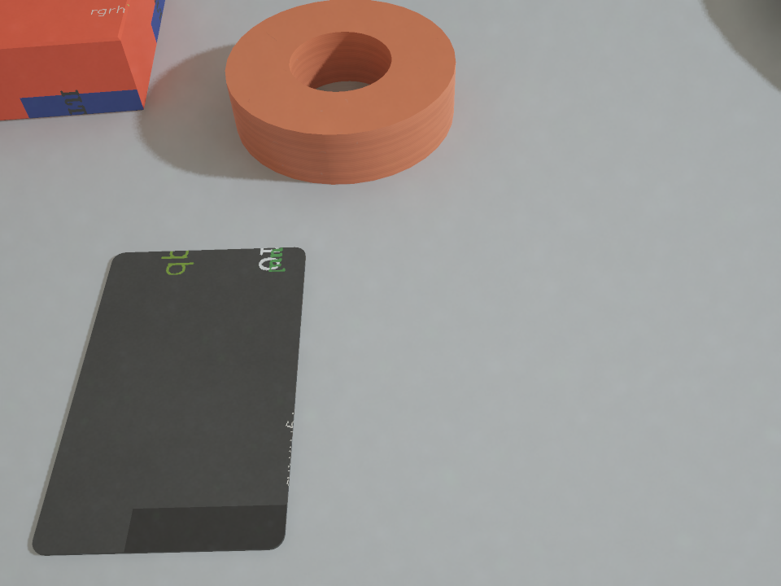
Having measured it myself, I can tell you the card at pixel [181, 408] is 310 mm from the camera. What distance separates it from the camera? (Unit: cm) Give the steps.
Depth: about 31.0 cm, as given
Answer: 31.0 cm
